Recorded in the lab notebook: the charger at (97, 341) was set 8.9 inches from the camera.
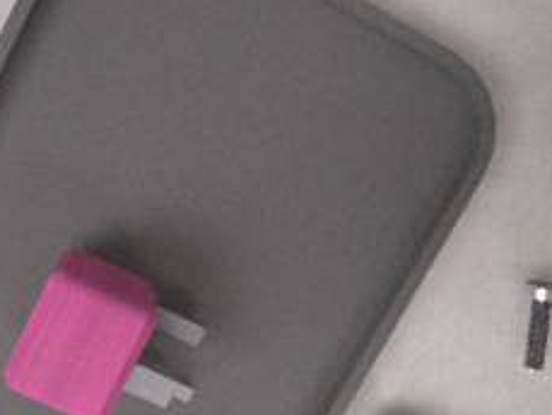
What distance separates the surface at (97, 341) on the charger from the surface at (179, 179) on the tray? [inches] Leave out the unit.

3

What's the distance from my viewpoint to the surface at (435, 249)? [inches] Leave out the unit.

11.3

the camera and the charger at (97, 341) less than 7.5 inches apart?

no

